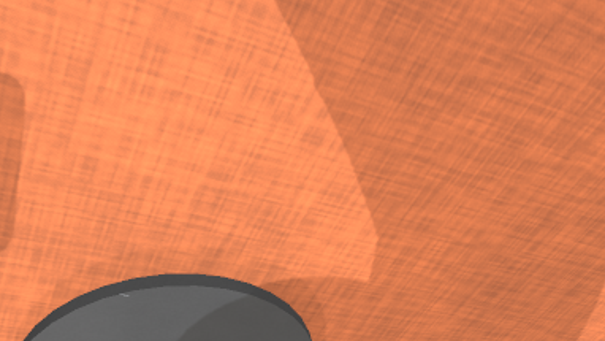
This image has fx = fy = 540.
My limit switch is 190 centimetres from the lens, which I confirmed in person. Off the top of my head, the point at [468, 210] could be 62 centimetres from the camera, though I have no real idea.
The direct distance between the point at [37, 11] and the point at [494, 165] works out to 11 centimetres.
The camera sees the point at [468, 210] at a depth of 14 centimetres.
